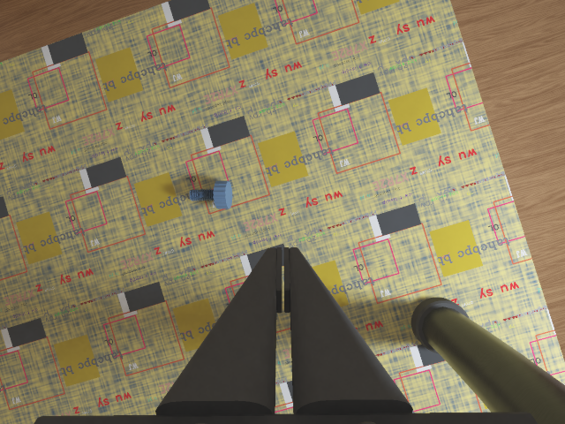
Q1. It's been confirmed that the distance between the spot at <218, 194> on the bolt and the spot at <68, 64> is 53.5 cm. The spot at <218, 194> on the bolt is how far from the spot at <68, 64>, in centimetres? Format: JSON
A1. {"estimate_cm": 53.5}

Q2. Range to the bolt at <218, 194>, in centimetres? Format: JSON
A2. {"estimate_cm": 57}

